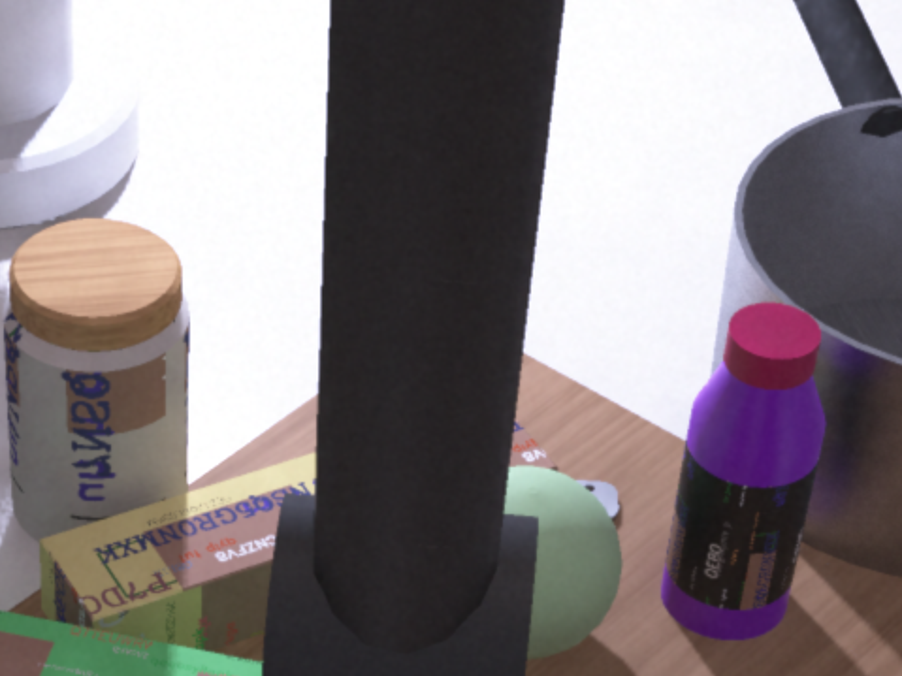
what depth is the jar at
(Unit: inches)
38 inches.
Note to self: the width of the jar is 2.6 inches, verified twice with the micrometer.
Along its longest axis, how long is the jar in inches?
4.3 inches.
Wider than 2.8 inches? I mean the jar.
Nope.
